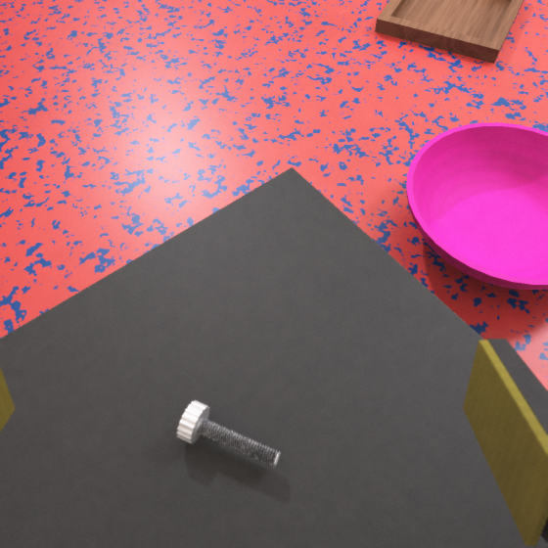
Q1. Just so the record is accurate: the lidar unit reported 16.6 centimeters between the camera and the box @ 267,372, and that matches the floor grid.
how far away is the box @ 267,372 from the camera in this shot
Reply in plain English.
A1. In camera coordinates, the box @ 267,372 has a depth of 16.6 centimeters.

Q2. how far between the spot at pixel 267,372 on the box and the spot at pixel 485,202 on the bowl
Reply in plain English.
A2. The distance from the spot at pixel 267,372 on the box to the spot at pixel 485,202 on the bowl is 18.6 centimeters.

